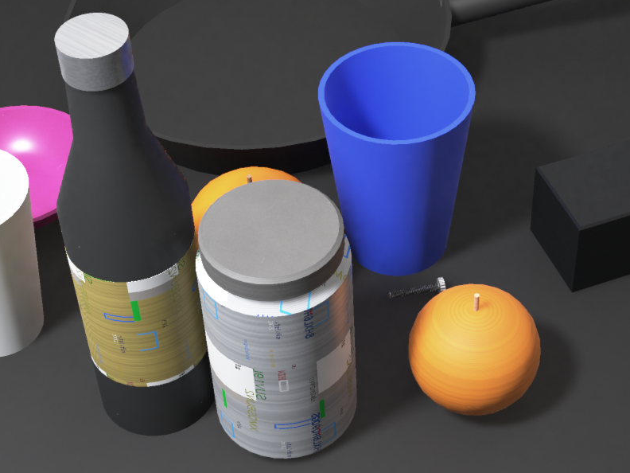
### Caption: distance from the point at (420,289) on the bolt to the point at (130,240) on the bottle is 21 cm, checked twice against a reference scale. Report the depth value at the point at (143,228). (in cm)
65 cm

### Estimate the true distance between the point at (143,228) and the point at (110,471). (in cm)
15 cm

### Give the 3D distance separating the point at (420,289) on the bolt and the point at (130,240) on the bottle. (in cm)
21 cm

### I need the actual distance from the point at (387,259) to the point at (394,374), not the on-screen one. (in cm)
7 cm

